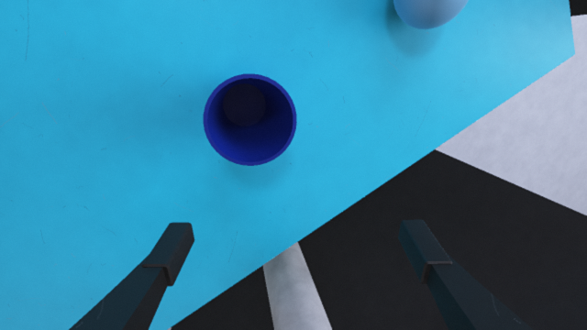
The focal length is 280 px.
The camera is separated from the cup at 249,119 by 12in.
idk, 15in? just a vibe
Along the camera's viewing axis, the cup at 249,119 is 12in out.
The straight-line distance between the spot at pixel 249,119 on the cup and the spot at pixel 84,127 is 6in.
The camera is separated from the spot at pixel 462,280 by 3in.
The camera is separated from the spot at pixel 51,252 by 12in.
